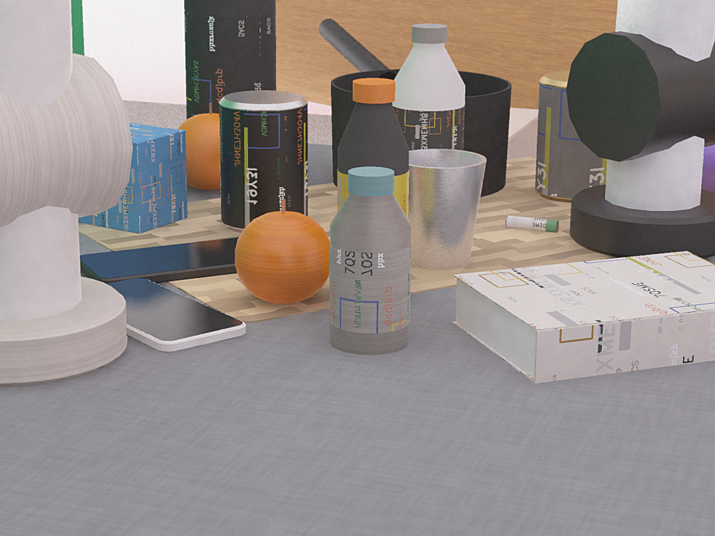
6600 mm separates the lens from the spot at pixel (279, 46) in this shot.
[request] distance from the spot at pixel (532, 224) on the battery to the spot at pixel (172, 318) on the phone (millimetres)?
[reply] Straight line: 378 mm.
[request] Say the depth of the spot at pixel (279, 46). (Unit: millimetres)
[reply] According to the information above, 6600 mm.
